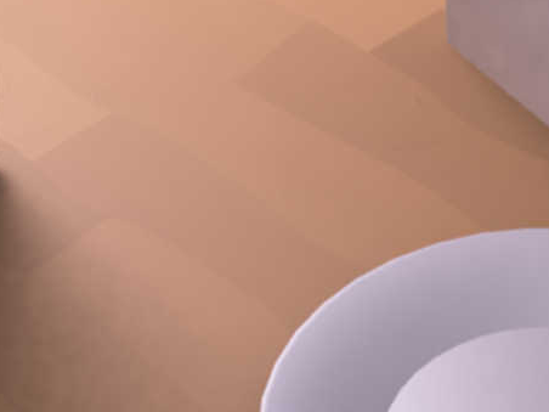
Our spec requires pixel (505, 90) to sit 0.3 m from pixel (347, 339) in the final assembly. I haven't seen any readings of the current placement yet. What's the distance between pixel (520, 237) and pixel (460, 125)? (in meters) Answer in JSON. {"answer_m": 0.11}
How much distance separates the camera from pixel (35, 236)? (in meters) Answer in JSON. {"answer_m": 1.41}
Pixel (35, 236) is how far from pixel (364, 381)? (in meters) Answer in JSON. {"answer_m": 0.2}
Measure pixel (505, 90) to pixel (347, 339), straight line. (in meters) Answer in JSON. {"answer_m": 0.21}
